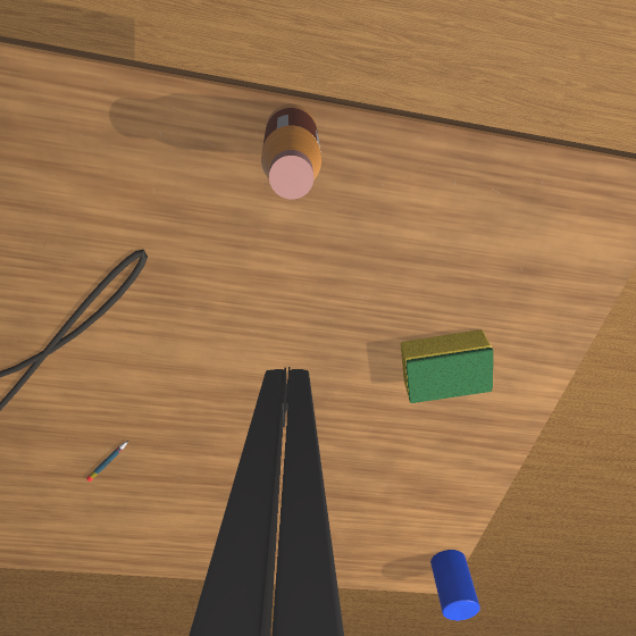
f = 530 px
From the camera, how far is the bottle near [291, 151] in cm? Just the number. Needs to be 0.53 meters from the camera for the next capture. 35.3
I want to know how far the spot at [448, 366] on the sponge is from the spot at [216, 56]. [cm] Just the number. 102.8
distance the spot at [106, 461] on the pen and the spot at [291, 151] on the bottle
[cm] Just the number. 49.1
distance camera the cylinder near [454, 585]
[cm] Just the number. 76.2
